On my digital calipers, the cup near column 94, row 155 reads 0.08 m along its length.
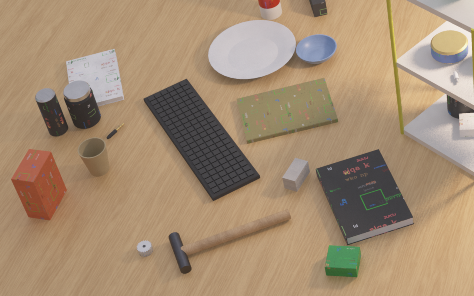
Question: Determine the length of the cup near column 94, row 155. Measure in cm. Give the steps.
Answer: Real size ≈ 8.0 cm (from the question)
So the length is 8.0 cm.
